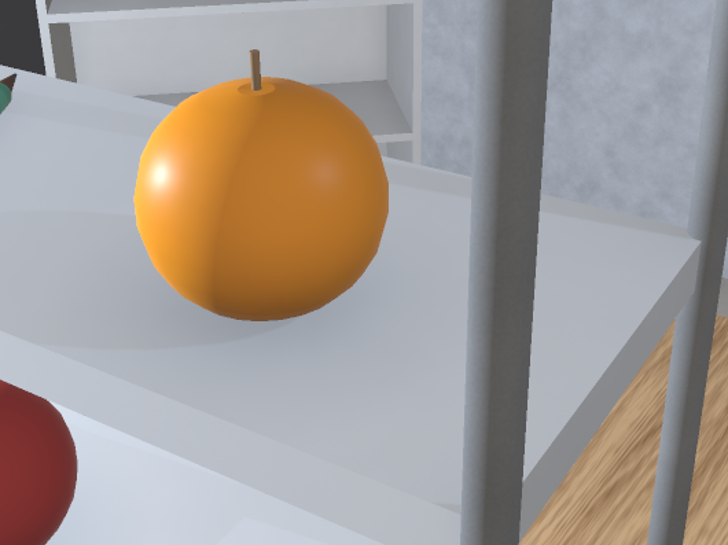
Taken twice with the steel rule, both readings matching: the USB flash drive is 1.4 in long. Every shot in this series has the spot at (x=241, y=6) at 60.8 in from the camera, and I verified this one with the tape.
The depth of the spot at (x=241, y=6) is 60.8 in.
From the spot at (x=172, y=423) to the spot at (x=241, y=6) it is 54.9 in.
